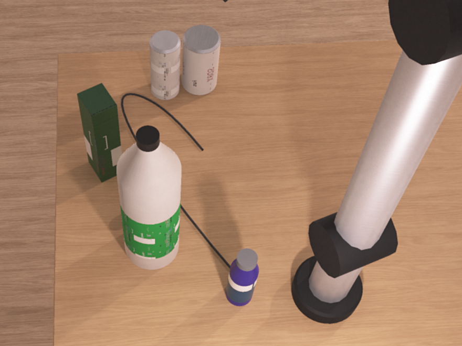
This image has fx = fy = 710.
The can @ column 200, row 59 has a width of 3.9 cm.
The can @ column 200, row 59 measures 3.9 cm across.
